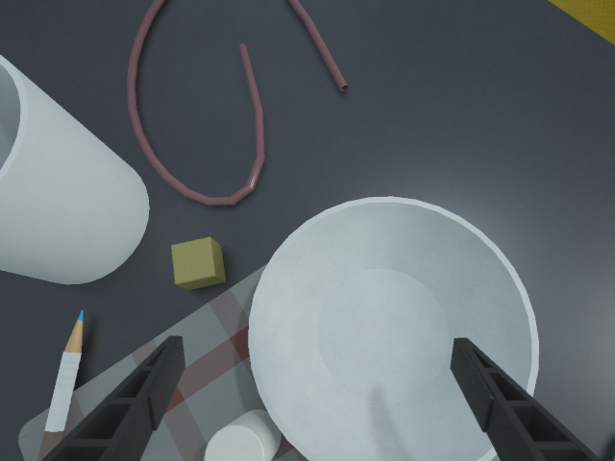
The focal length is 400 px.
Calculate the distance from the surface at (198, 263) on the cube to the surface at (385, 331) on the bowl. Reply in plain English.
Looks like 4.3 inches.
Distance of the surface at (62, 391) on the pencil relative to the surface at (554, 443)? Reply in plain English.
It's about 9.2 inches.
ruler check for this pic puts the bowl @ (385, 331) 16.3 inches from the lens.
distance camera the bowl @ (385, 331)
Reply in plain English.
16.3 inches, as you mentioned.
